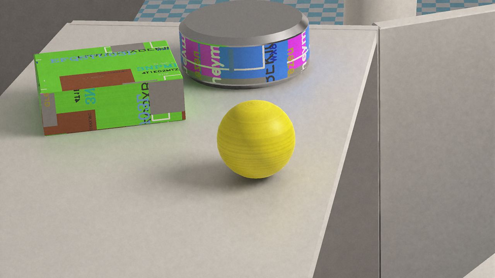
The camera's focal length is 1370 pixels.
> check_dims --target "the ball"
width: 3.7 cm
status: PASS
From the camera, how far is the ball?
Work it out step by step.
Actual size: about 3.7 cm, as given
Edges: (217, 139), (294, 139)
Size in pixels = 294 - 217 = 77 px
Depth = focal length * actual size / size in pixels = 1370 * 3.7 / 77 = 65.8 cm
